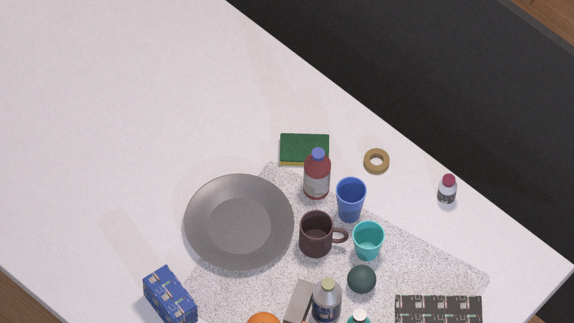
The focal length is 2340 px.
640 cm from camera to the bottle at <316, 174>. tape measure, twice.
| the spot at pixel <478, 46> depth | 639 cm |
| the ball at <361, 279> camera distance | 632 cm |
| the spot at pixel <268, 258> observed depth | 641 cm |
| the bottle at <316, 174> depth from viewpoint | 640 cm |
